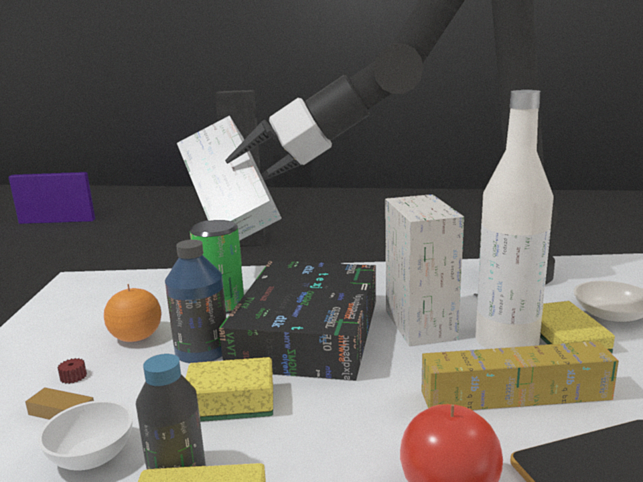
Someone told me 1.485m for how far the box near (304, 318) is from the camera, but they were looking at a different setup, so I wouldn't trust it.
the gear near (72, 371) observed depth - 0.676m
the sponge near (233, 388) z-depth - 0.594m
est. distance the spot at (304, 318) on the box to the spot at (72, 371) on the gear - 0.272m
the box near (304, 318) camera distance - 0.685m
